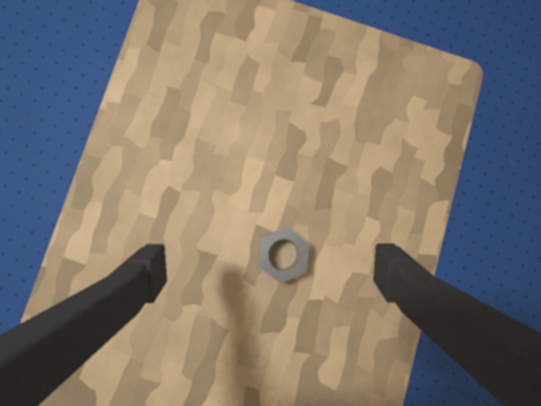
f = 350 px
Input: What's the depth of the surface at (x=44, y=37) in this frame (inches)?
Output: 9.8 inches
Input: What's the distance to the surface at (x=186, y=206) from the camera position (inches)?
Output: 9.6 inches
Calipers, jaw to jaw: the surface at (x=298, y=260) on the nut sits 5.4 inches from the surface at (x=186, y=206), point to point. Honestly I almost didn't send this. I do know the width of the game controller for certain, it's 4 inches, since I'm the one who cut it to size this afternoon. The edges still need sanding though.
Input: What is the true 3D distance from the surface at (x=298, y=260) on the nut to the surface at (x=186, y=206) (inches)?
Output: 5.4 inches
